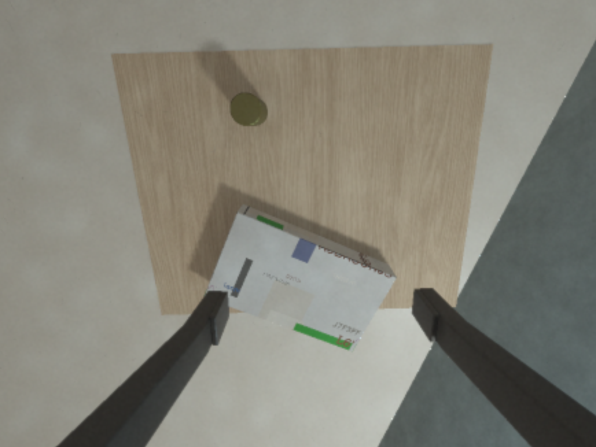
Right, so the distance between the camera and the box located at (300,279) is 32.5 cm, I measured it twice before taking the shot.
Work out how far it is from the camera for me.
32.5 cm
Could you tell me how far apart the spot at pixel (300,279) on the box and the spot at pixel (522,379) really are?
24.6 cm
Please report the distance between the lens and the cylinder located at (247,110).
25.4 cm
